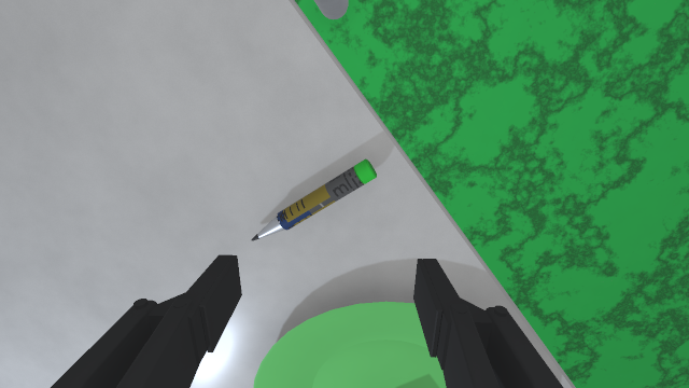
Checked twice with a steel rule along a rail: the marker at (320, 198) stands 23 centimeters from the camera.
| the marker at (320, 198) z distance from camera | 23 centimeters |
